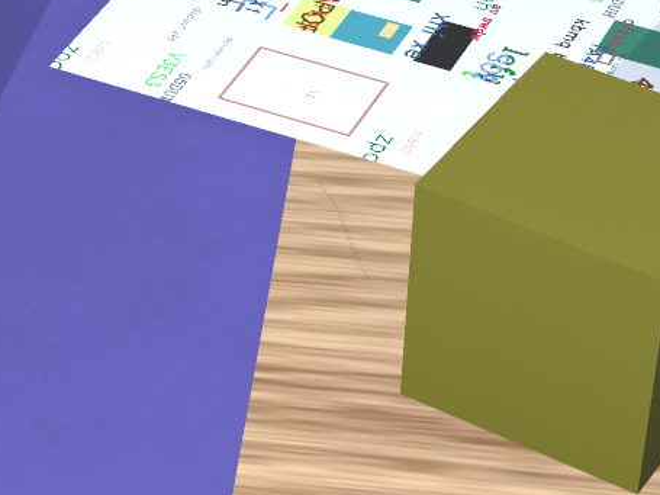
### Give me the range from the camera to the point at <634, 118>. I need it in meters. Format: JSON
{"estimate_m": 0.349}

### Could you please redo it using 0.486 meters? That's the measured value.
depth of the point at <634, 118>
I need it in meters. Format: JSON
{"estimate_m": 0.486}

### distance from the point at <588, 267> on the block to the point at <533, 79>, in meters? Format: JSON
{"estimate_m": 0.049}

